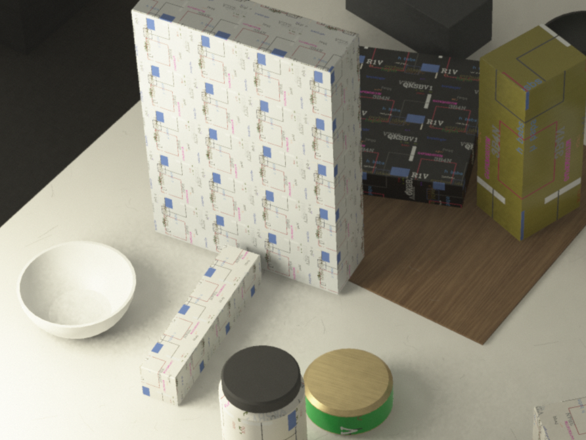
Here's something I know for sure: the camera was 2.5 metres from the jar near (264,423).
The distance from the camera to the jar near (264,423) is 2.5 metres.
